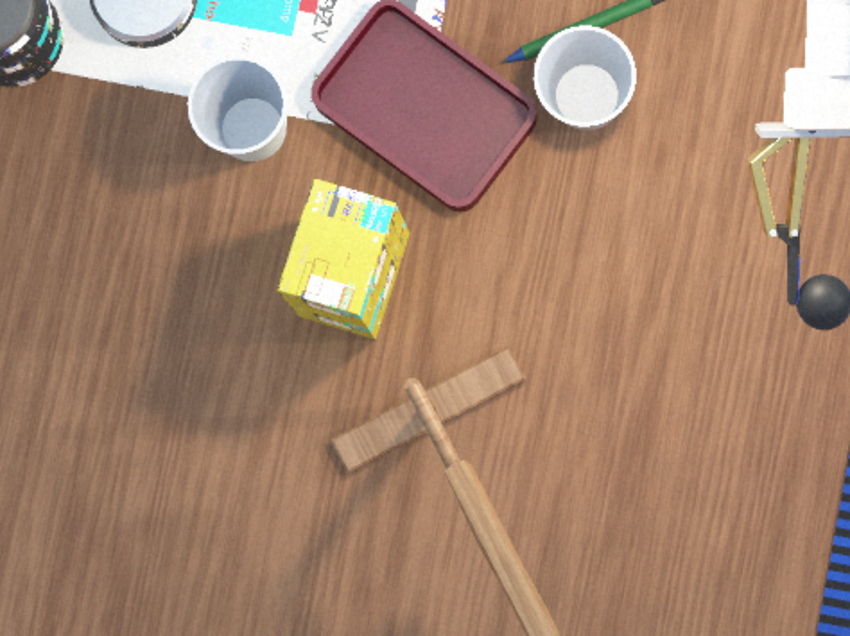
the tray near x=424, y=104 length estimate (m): 0.17
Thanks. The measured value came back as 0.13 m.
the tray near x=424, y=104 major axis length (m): 0.13
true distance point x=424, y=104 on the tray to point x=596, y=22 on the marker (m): 0.12
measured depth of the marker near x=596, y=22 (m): 2.24
